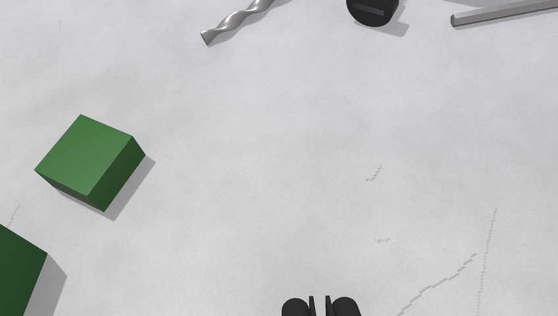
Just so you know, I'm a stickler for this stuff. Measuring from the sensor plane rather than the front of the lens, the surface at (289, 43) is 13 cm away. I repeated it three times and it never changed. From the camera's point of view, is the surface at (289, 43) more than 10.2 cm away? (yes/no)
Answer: Yes.
